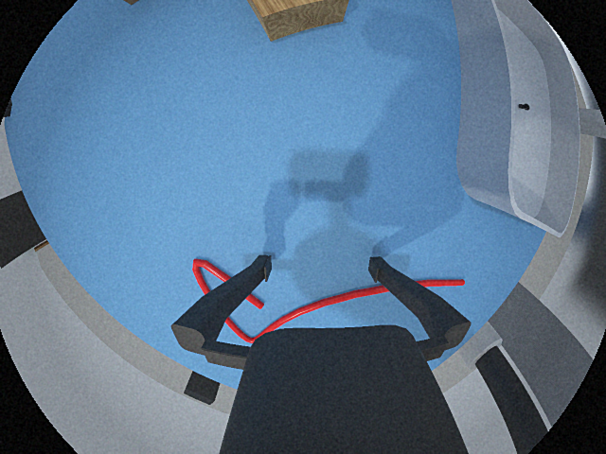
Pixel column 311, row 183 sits 131 millimeters from the camera.
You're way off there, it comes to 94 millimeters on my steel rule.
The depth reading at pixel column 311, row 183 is 94 millimeters.
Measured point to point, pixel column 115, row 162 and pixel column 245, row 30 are 117 millimeters apart.
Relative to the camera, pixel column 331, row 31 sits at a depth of 65 millimeters.
